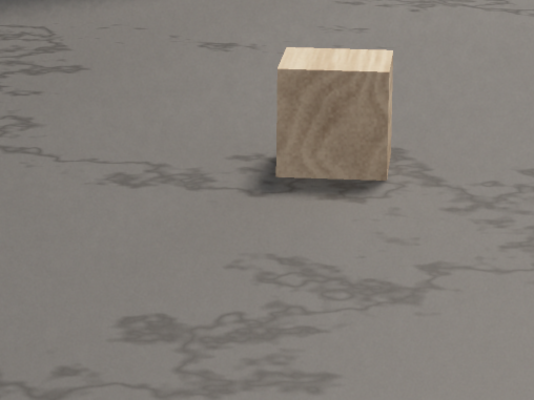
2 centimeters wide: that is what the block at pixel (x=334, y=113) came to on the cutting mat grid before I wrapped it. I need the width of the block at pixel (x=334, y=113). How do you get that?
Physical size = 2.0 cm (as stated)
So the width is 2.0 cm.
